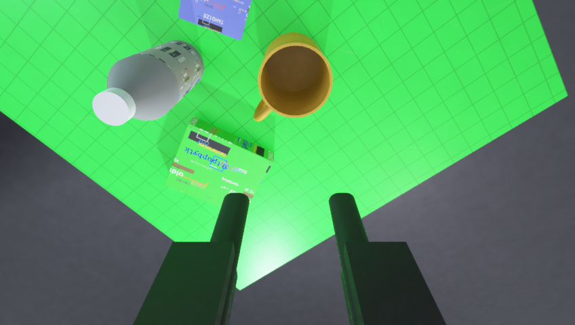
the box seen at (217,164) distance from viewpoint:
470 mm
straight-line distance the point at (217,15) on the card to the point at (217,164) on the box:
211 mm
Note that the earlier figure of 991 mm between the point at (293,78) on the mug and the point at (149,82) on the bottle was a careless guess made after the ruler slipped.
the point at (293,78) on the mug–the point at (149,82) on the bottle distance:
208 mm
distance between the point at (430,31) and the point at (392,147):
176 mm
